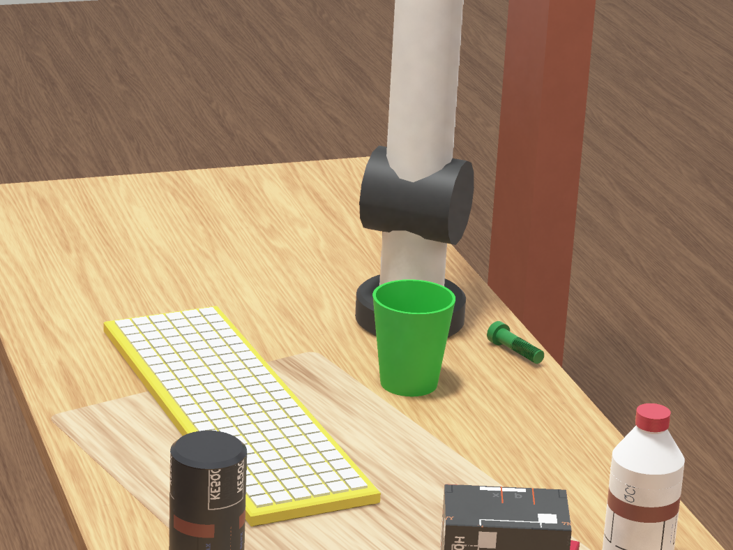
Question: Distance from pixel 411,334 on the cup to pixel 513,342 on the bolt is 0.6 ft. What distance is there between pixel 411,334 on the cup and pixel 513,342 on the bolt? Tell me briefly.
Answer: 0.6 ft, going by the figure you gave.

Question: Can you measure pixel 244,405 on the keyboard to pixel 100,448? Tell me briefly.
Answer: 0.5 ft

